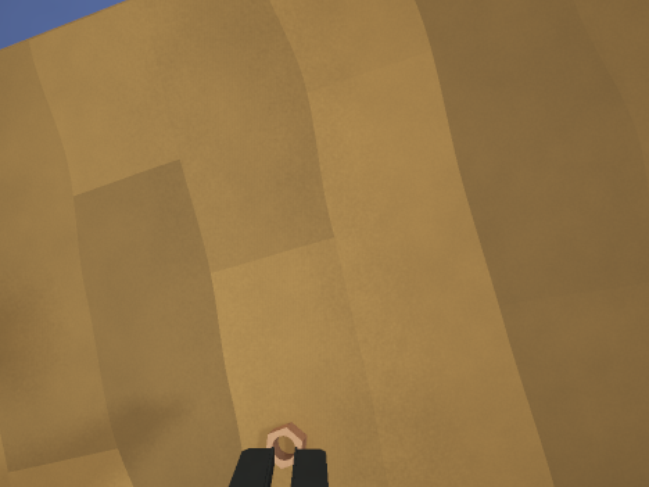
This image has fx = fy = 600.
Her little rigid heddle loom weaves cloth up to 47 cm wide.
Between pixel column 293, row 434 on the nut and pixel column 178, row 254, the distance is 7.9 cm.
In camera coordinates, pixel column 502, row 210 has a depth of 20.1 cm.
